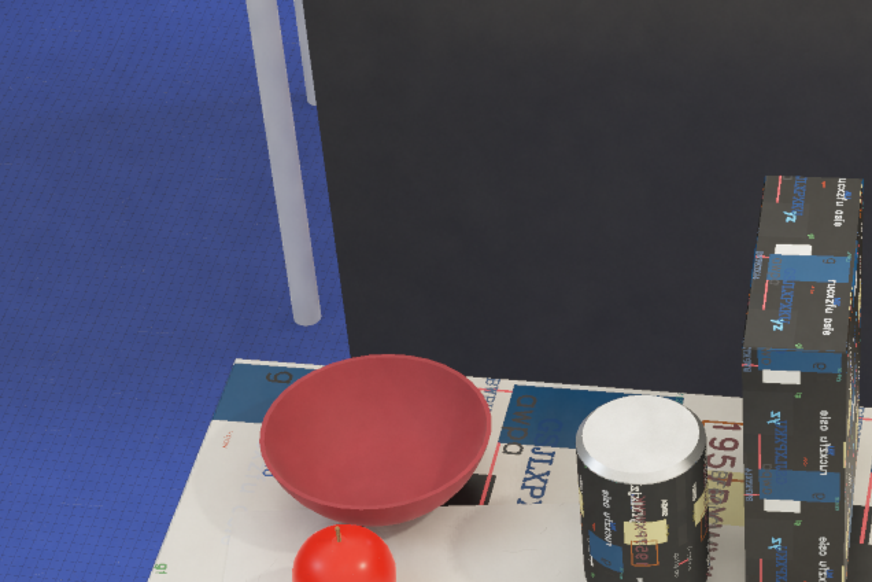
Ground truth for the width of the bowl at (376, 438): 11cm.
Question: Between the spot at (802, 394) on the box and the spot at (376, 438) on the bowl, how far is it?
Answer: 27cm.

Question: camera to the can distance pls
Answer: 132cm.

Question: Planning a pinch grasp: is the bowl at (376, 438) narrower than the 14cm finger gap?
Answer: Yes.

